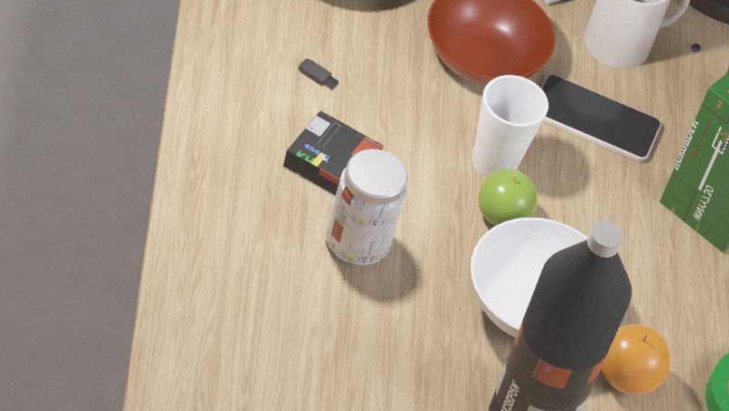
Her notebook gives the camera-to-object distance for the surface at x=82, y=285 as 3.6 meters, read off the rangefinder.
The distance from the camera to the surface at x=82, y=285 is 3.6 meters.
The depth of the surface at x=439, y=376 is 2.5 meters.
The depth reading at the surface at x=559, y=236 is 2.6 meters.
